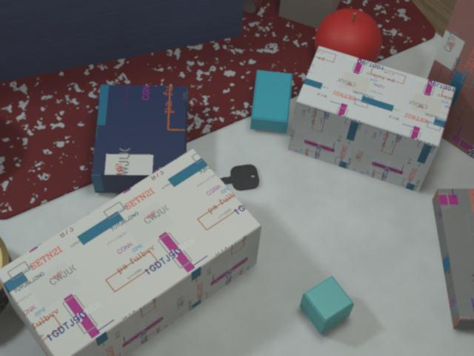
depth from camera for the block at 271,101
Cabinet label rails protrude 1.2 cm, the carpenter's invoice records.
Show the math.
True size ≈ 5.5 cm
Opposite edges: (268, 131), (275, 72)
Apparent size = √((275 - 268)² + (131 - 72)²) = 59 px
Focal length ≈ 830 px
Depth = focal length × true size / apparent size = 830 × 5.5 / 59 = 77.4 cm
